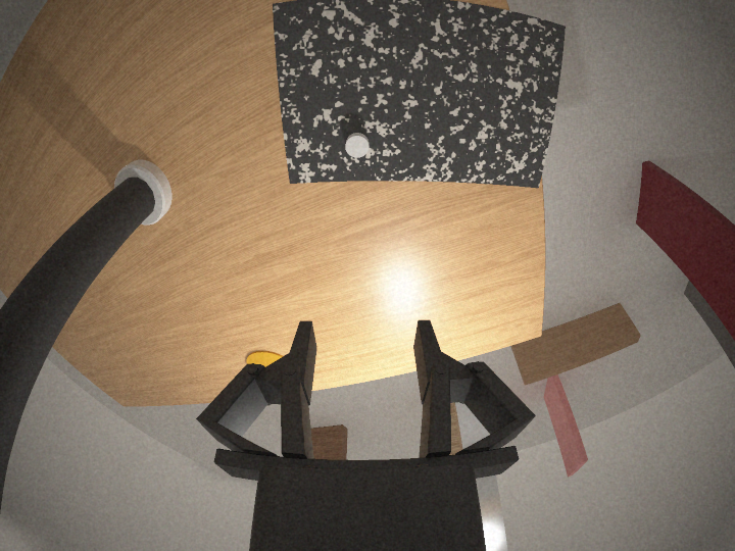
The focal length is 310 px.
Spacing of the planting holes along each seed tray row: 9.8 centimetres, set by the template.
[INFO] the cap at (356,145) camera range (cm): 30.6
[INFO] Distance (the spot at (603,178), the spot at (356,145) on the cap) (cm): 141.5
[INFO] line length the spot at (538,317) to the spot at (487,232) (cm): 22.8
